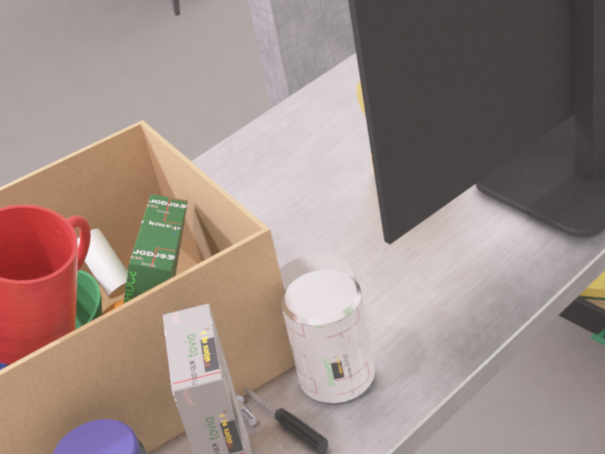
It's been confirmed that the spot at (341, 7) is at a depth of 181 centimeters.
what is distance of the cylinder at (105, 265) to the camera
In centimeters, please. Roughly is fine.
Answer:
88 centimeters
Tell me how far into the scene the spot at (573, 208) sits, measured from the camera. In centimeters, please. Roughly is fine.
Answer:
96 centimeters
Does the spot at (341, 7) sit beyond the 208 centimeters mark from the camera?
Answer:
no
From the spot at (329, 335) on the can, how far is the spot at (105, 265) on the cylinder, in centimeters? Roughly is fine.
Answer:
21 centimeters
